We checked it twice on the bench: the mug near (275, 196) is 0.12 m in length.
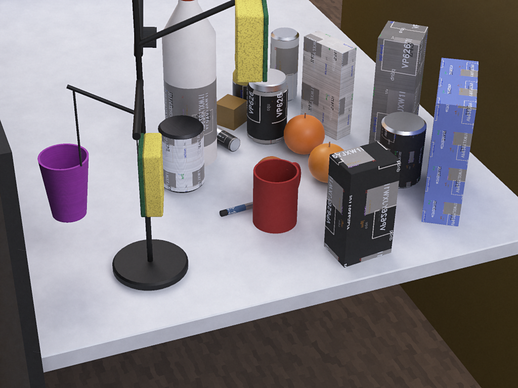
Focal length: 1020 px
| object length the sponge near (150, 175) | 0.11 m |
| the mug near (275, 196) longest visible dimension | 0.12 m |
